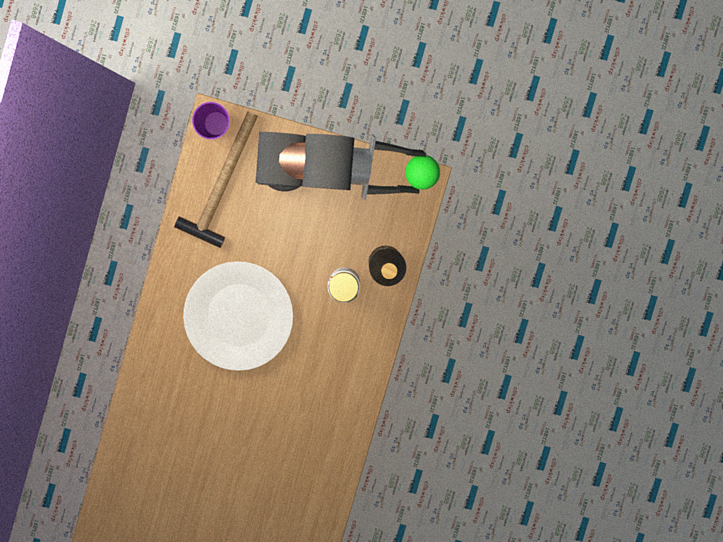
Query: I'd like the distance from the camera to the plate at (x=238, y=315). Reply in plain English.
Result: Somewhere near 2.48 metres.
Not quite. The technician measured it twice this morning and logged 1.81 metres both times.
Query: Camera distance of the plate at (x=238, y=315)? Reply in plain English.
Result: The depth is 1.81 metres.
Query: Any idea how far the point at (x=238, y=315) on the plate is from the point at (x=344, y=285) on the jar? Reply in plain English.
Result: 0.21 metres
